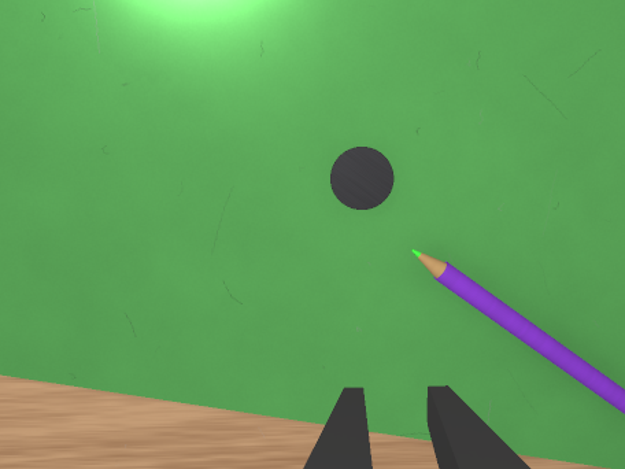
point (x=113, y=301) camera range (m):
0.206
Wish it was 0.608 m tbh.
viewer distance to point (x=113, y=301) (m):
0.206
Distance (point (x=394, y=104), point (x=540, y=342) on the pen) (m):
0.101
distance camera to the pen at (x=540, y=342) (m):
0.191
